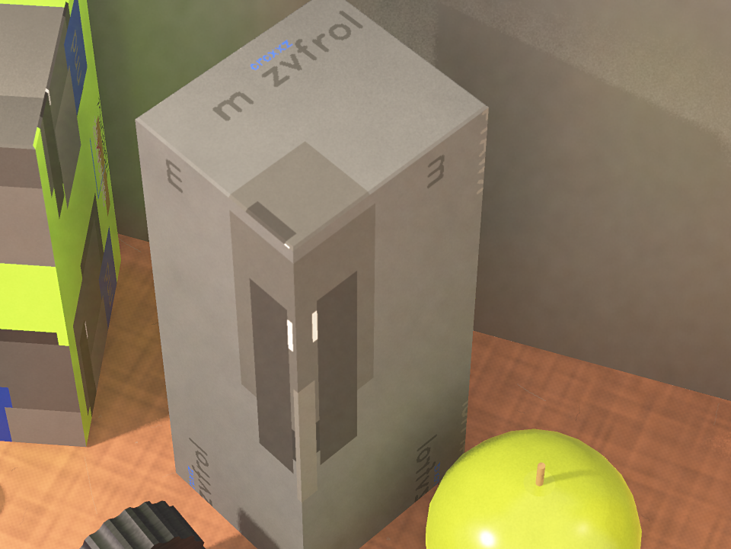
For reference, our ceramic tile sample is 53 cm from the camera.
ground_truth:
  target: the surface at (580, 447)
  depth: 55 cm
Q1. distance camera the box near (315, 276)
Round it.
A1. 48 cm

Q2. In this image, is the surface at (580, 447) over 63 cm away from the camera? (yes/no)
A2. no

